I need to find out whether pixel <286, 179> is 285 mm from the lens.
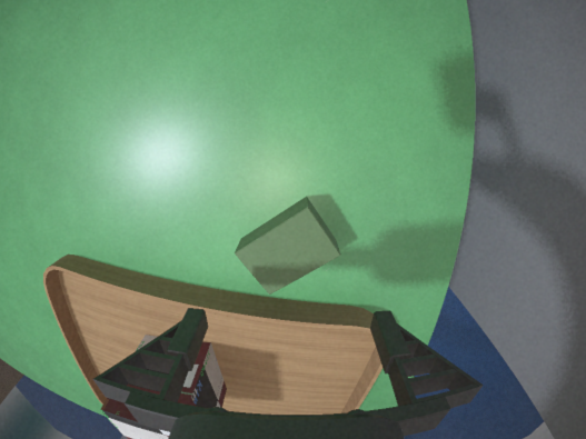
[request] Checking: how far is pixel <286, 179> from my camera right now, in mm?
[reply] 145 mm
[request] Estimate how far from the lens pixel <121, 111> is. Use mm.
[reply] 130 mm
